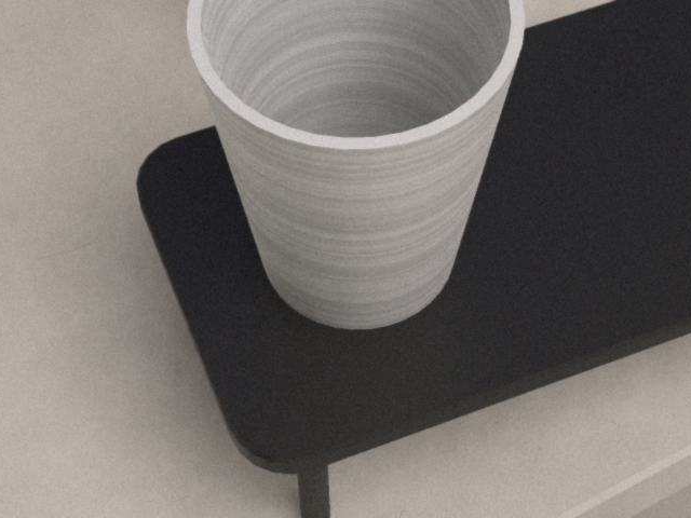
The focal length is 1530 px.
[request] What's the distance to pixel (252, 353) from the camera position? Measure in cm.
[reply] Pixel (252, 353) is at a depth of 39.4 centimetres.
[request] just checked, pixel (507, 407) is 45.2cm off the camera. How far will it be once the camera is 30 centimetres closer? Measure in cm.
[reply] It works out to 15.2 centimetres.
